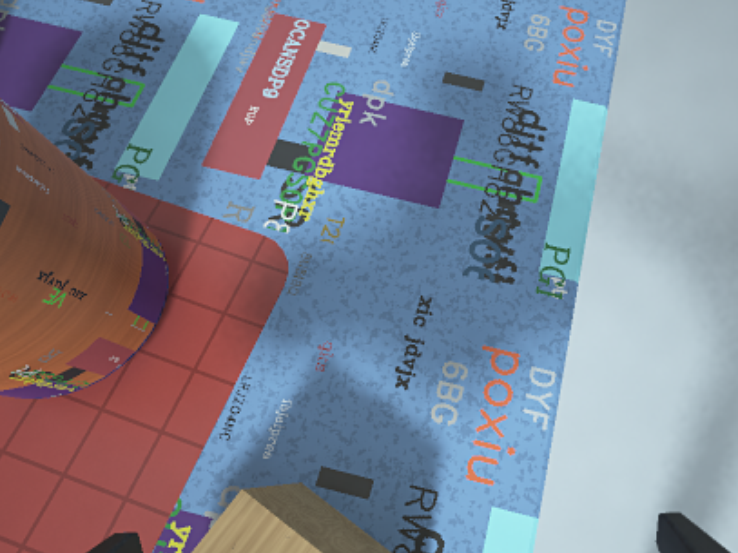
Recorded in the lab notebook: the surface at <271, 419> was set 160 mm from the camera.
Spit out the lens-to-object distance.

That's 160 mm.

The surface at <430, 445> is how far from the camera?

It's 149 mm away.

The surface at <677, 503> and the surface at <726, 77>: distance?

1241 mm

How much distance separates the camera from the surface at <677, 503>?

859 mm from the camera.

